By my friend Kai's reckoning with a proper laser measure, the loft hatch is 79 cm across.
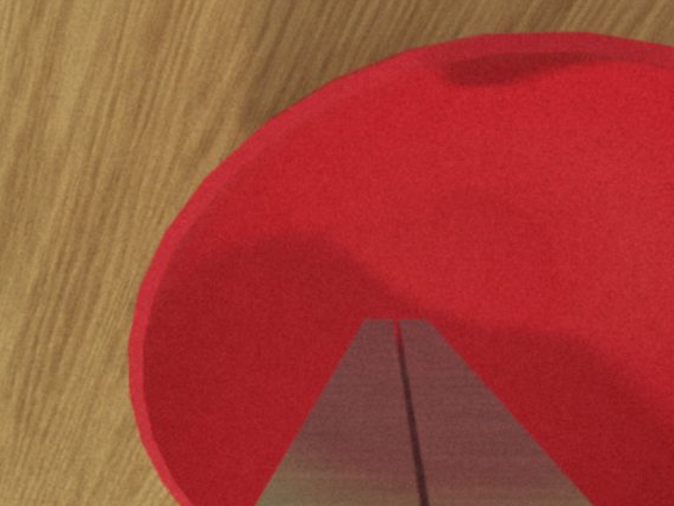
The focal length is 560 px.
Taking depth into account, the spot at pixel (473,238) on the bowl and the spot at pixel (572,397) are 6.3 cm apart.
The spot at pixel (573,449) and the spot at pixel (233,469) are 10.4 cm apart.
